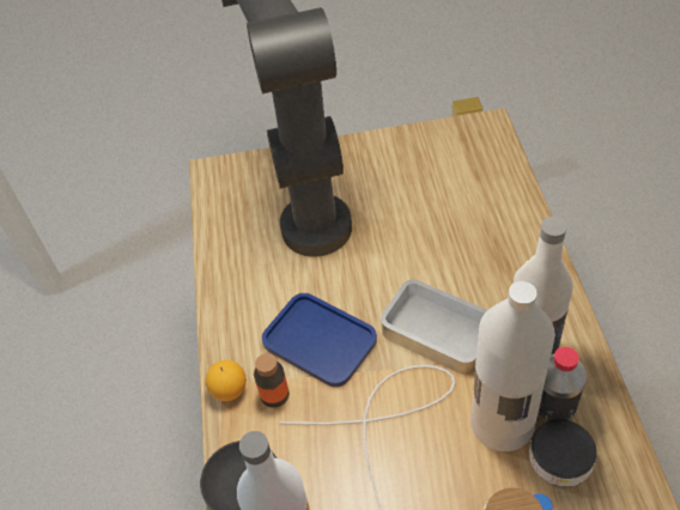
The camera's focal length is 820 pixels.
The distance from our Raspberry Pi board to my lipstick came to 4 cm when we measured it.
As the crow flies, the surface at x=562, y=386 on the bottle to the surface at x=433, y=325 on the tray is 25 cm.
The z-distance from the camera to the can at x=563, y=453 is 109 cm.
